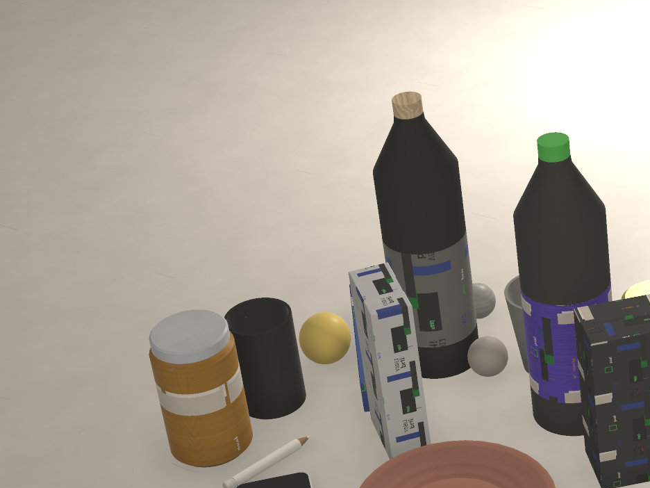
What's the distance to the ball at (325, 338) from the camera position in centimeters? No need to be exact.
195 cm.
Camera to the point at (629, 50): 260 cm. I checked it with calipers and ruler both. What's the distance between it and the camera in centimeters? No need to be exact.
260 cm.
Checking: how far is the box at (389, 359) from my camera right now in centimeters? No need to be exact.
177 cm.
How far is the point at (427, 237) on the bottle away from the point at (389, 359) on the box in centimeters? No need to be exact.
16 cm.
